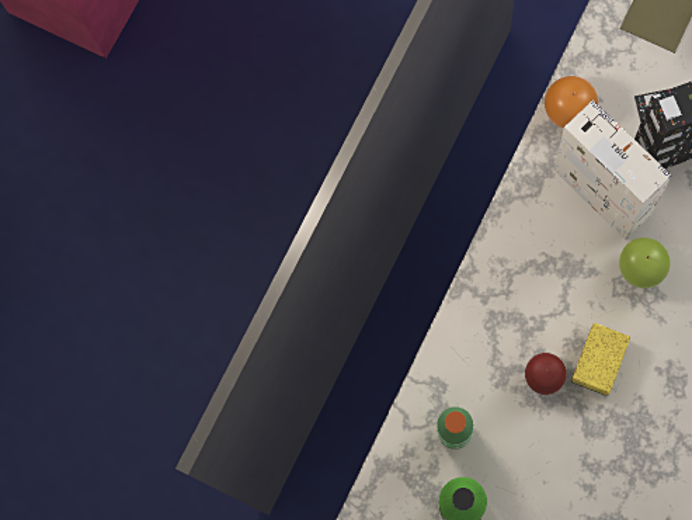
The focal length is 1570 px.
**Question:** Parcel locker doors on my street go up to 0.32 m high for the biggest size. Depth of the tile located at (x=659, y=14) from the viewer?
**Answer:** 2.51 m

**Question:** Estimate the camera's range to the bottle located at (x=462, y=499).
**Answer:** 2.13 m

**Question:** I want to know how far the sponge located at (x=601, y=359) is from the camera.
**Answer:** 2.33 m

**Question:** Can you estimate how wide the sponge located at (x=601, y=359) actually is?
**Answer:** 0.06 m

